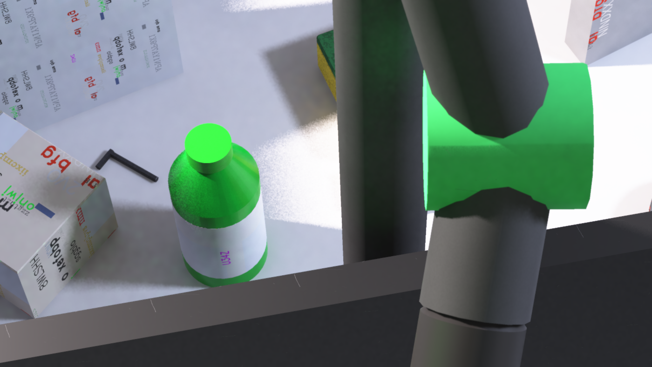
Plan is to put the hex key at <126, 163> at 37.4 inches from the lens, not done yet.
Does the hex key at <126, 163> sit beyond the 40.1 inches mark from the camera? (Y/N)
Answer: Y.
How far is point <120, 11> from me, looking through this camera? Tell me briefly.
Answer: Looks like 47.3 inches.
